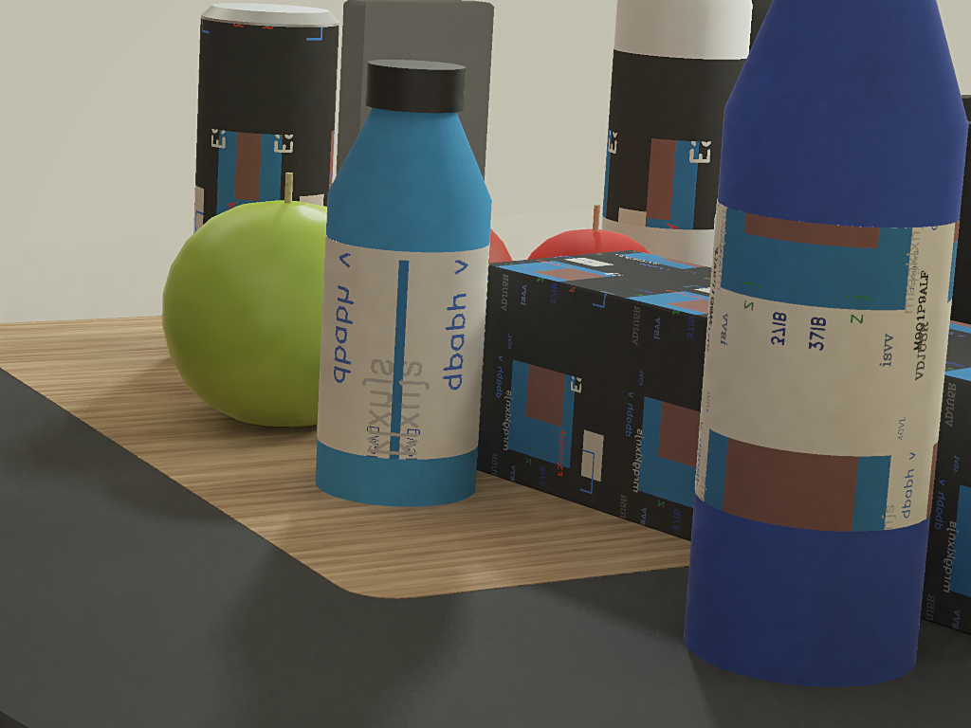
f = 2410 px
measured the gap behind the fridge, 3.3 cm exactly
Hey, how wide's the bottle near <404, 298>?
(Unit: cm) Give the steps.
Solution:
Depth ≈ 73.6 cm
Endpoints: (323, 279), (487, 287)
Apparent size = sqrt((487 - 323)^2 + (287 - 279)^2) = 164 px
True size = depth * apparent size / focal length = 73.6 * 164 / 2410 = 5.0 cm
